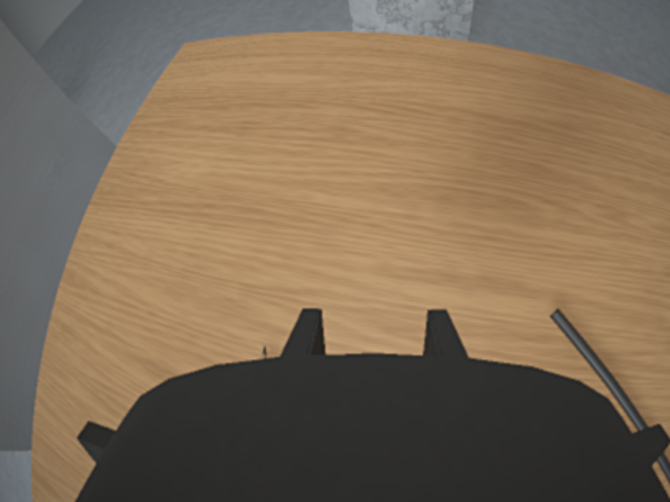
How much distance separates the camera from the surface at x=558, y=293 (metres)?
0.141 m
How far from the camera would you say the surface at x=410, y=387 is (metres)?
0.023 m
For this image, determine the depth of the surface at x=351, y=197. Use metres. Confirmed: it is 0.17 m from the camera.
0.17 m
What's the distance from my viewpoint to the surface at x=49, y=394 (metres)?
0.166 m
